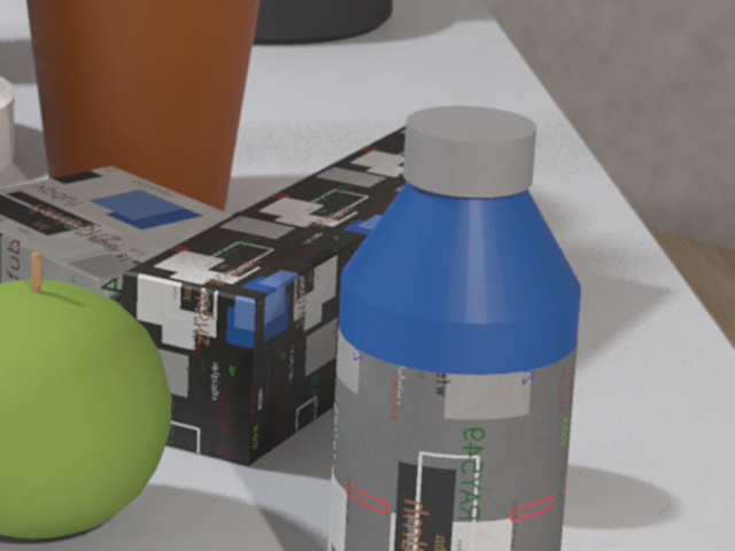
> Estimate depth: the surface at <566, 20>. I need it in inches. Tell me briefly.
The depth of the surface at <566, 20> is 145.4 inches.
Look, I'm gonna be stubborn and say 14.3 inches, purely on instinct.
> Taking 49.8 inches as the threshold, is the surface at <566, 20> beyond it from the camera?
Yep
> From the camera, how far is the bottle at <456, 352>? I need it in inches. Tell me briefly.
The depth of the bottle at <456, 352> is 22.7 inches.
